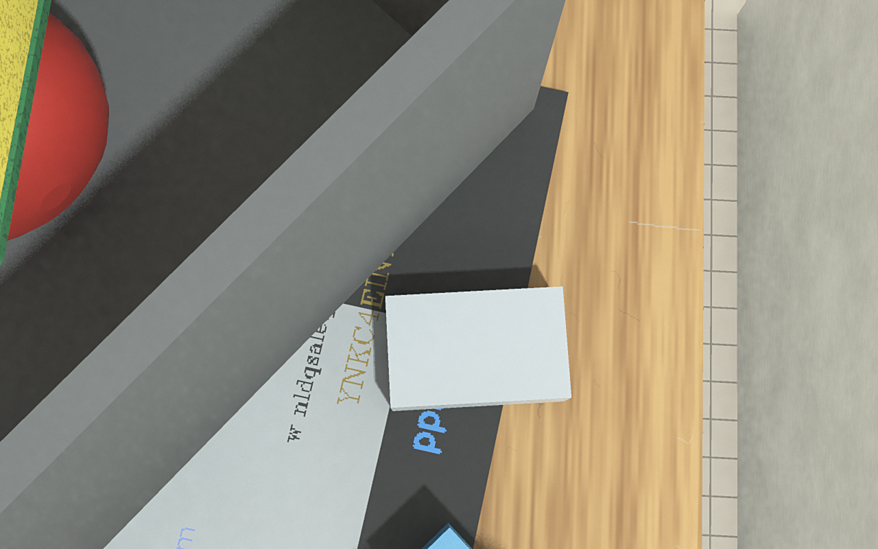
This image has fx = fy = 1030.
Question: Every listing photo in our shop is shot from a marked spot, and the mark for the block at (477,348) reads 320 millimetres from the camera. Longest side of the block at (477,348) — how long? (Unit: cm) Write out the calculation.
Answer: Depth = 32.0 cm (given)
Endpoints: (388, 353), (567, 343)
Span in pixels = sqrt((567 - 388)**2 + (353 - 343)**2) = 179 px
Physical span = depth * span in pixels / focal length = 32.0 * 179 / 1030 = 5.6 cm
